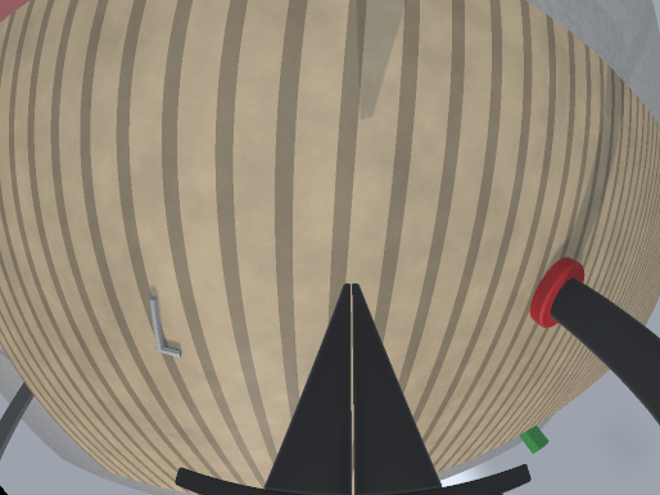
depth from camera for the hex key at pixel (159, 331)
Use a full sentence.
The hex key at pixel (159, 331) has a depth from the camera of 18.3 centimeters.

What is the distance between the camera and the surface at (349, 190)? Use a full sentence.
The scene depth at the surface at (349, 190) is 16.7 centimeters.

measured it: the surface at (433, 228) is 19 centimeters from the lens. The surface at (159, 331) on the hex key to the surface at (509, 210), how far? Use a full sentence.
The distance from the surface at (159, 331) on the hex key to the surface at (509, 210) is 31.2 centimeters.

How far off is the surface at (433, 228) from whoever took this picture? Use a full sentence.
The surface at (433, 228) has a depth from the camera of 19 centimeters.

